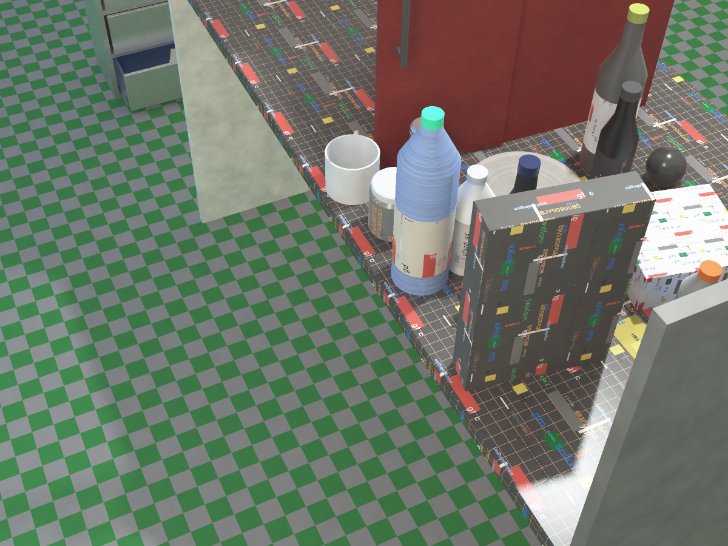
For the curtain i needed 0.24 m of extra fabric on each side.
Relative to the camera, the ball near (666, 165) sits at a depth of 1.63 m.
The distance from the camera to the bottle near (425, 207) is 1.37 m.
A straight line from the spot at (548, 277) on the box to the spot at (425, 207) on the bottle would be 0.21 m long.
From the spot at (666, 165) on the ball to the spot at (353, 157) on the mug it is 0.52 m.
